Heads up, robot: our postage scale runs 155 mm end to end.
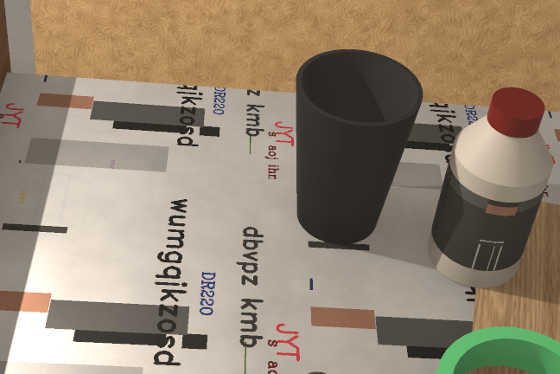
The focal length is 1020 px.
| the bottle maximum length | 127 mm |
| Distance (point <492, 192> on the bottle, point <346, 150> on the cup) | 86 mm |
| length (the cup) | 120 mm |
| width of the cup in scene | 64 mm |
